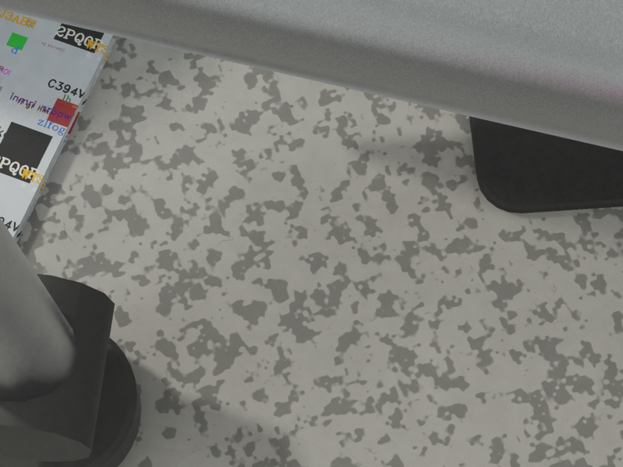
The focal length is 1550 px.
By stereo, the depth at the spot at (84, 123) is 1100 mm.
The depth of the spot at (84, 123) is 1100 mm.
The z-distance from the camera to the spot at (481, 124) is 1091 mm.
